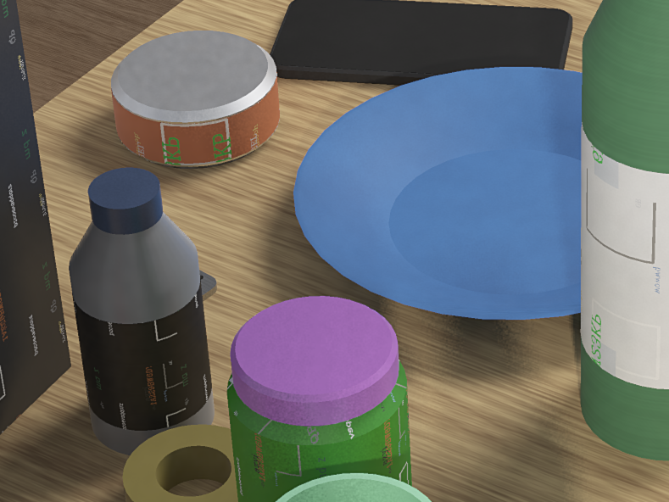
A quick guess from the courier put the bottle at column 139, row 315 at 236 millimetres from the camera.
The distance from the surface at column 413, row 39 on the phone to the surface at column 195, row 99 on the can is 146 millimetres.
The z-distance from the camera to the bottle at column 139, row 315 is 1035 millimetres.
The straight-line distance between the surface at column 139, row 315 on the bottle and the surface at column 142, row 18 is 1692 millimetres.
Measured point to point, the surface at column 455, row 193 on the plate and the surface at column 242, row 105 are 117 millimetres apart.
